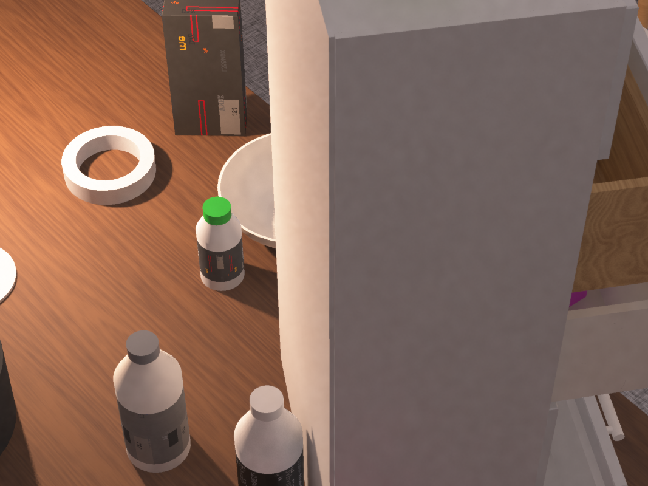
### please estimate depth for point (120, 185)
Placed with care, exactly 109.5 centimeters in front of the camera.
109.5 centimeters

